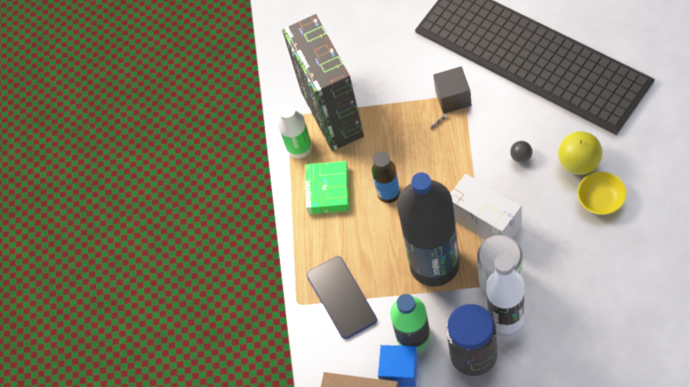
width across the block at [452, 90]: 0.06 m
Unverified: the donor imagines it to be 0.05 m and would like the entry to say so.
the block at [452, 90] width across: 0.06 m
